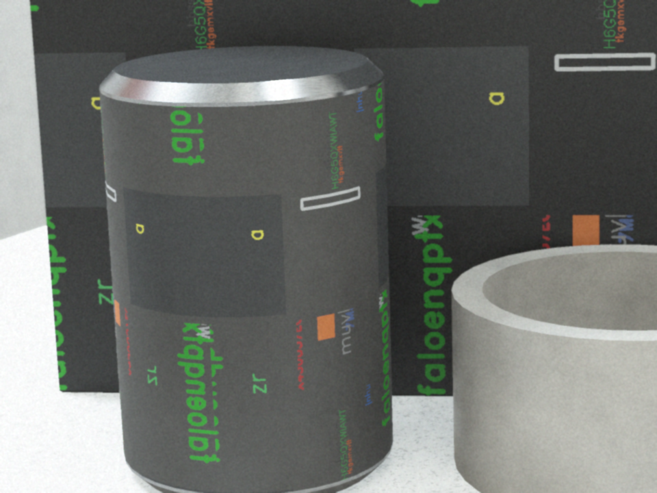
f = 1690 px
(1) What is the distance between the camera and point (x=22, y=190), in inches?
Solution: About 113.8 in.
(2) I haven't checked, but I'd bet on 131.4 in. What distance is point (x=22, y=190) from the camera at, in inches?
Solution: About 113.8 in.
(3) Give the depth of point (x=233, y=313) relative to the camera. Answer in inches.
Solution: About 16.5 in.
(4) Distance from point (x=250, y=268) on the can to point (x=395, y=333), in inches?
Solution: About 4.1 in.
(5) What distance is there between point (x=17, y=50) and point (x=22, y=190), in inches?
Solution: About 9.4 in.
